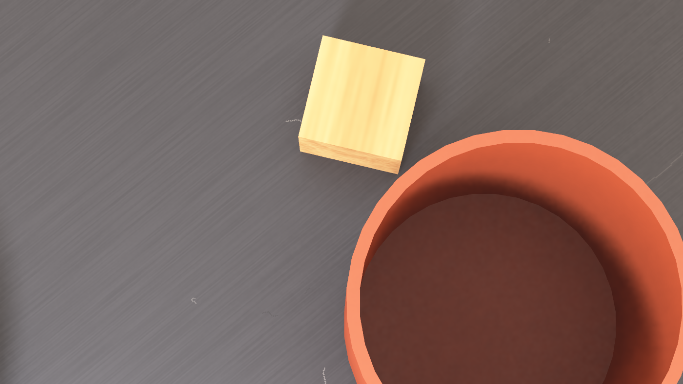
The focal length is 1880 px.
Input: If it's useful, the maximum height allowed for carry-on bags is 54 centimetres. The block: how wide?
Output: 2.8 centimetres
